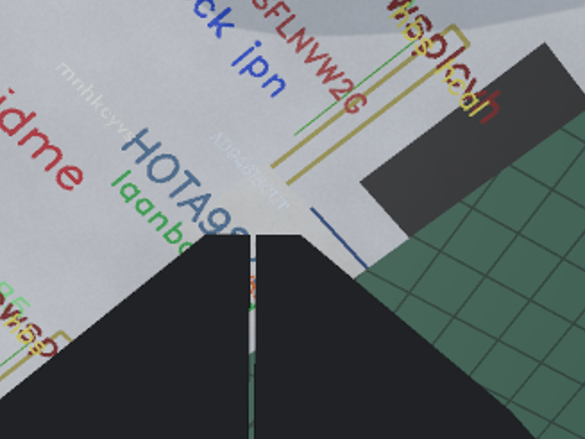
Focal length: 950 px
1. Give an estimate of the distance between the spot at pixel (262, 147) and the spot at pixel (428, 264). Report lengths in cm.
4.7 centimeters
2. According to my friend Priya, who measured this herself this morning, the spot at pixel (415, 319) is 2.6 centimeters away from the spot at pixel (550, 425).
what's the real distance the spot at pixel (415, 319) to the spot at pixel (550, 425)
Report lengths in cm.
2.6 centimeters
